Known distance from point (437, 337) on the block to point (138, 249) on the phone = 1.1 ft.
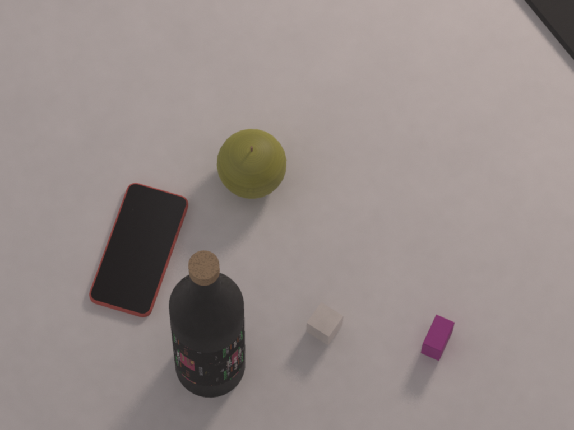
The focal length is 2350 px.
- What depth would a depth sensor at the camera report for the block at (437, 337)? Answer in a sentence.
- The block at (437, 337) has a depth from the camera of 8.1 ft.
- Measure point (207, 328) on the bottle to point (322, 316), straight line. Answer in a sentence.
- From point (207, 328) on the bottle to point (322, 316) it is 0.7 ft.
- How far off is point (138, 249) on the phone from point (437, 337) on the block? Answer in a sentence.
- The direct distance between point (437, 337) on the block and point (138, 249) on the phone works out to 1.1 ft.
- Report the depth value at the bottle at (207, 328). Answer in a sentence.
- The bottle at (207, 328) has a depth from the camera of 7.5 ft.
